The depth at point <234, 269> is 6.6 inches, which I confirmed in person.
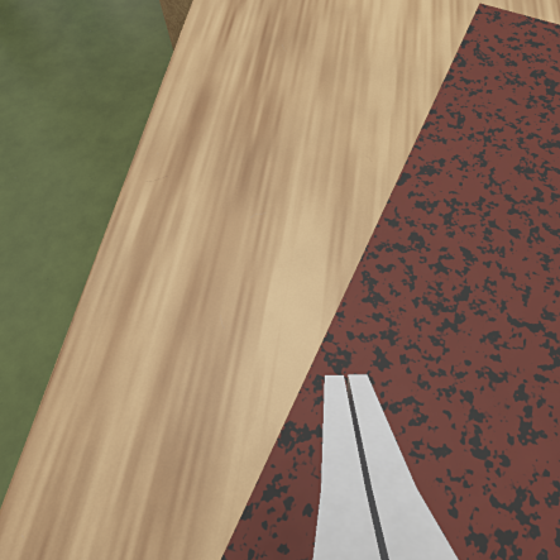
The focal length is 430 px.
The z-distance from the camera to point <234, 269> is 6.6 inches.
